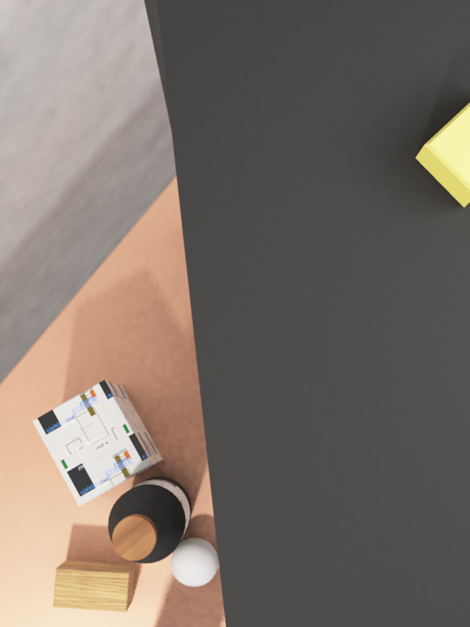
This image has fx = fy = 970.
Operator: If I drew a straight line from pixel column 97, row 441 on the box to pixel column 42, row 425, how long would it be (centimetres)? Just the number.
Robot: 4.6
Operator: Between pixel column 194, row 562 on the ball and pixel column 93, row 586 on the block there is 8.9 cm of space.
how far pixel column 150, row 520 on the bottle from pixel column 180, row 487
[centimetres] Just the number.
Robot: 19.9
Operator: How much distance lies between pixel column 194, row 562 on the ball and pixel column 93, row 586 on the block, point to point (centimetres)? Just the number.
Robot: 8.9
